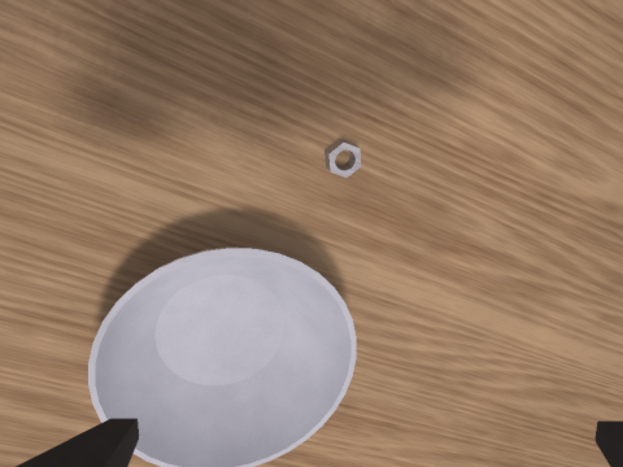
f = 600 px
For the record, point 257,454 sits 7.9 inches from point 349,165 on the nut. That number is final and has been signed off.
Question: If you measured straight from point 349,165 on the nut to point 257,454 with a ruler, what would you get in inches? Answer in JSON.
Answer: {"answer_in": 7.9}

